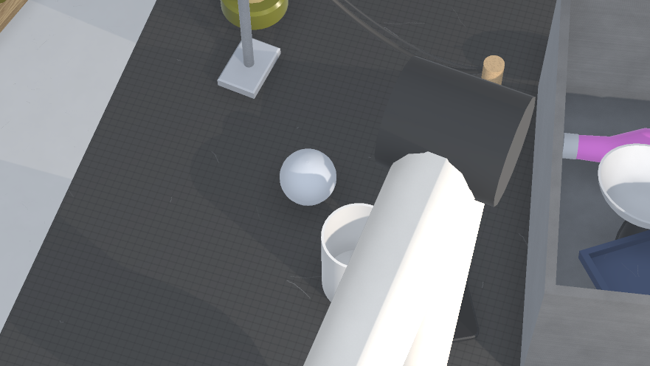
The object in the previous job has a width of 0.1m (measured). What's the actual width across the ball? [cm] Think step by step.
Depth ≈ 165.5 cm
Edges: (282, 164), (332, 189)
Span in pixels = √((332 - 282)² + (189 - 164)²) = 56 px
Focal length ≈ 1430 px
Actual span = depth × span in pixels / focal length = 165.5 × 56 / 1430 = 6.5 cm
